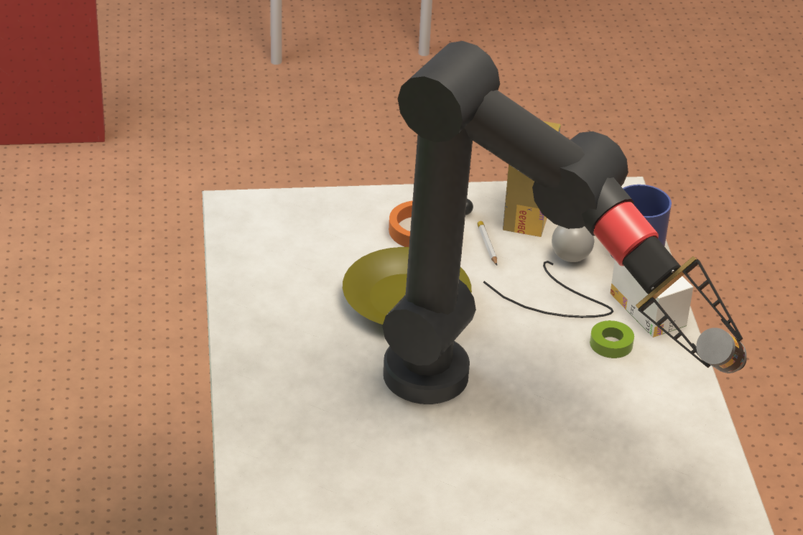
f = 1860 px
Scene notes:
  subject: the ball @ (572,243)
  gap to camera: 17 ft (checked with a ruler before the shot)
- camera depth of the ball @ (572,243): 17 ft
